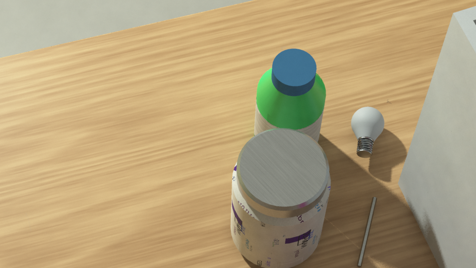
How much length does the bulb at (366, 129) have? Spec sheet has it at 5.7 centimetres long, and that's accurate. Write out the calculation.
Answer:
Real size: about 5.7 cm (your figure)
So the length is 5.7 cm.
